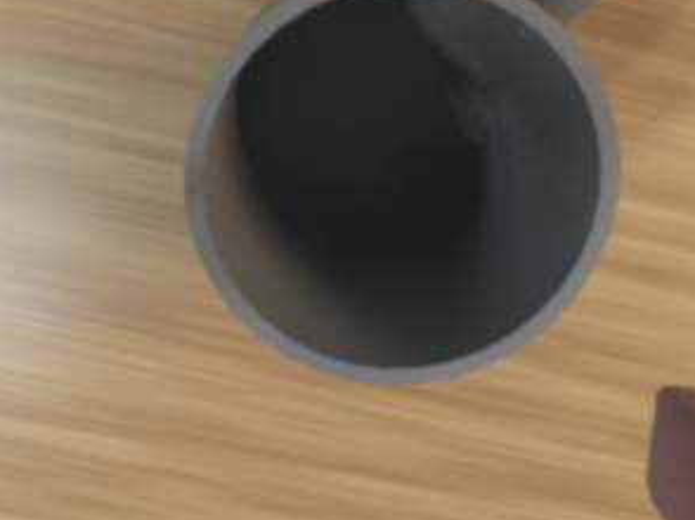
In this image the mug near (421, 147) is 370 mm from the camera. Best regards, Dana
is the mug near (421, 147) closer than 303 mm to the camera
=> nope
